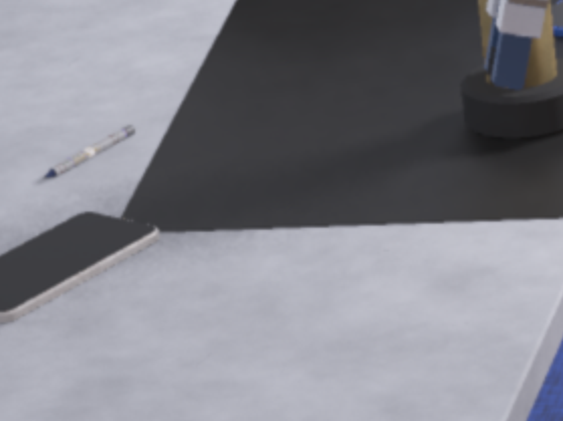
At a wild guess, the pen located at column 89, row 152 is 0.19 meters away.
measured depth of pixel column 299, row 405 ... 2.21 meters
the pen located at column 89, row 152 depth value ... 2.63 meters
